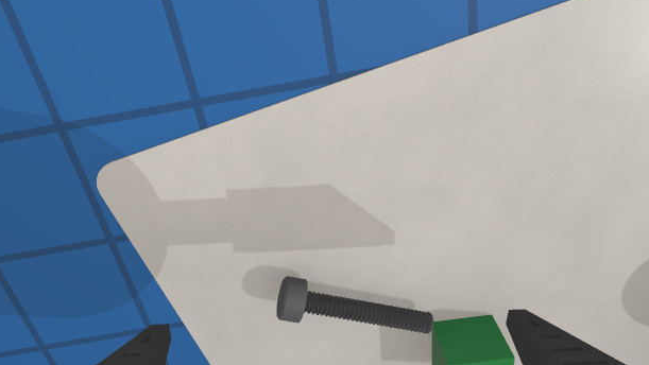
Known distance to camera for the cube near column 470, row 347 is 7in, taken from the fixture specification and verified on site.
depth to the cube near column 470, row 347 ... 7in
